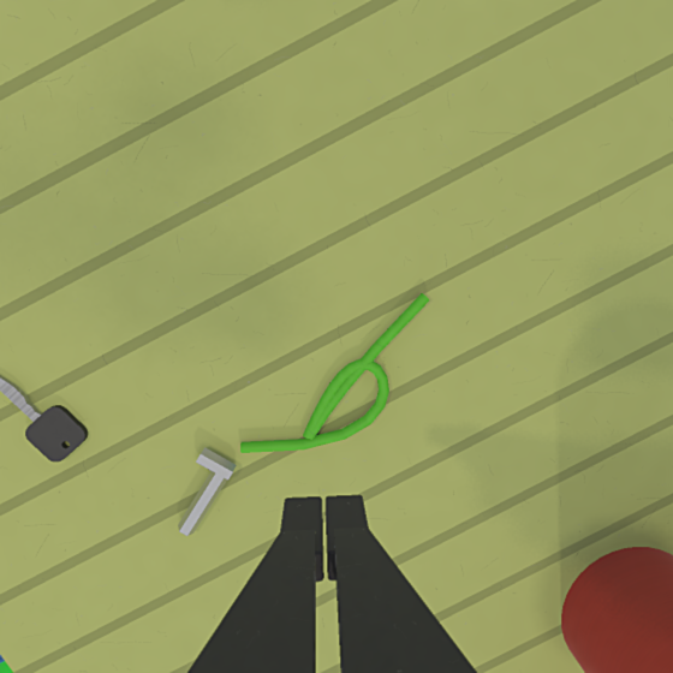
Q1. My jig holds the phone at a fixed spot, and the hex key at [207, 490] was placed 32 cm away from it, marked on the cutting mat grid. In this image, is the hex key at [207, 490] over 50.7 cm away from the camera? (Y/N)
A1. N

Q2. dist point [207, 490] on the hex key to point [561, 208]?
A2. 31.7 cm

